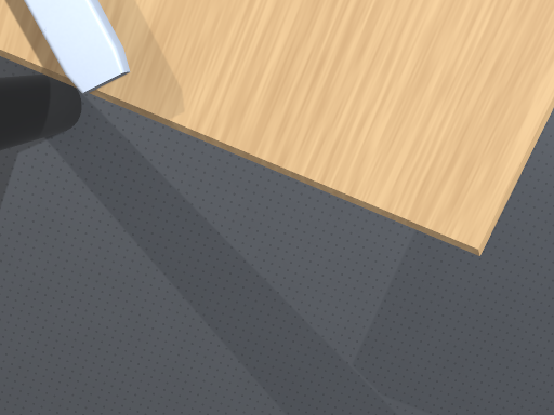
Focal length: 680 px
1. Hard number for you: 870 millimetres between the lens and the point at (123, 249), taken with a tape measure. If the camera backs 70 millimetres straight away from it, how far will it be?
940 millimetres
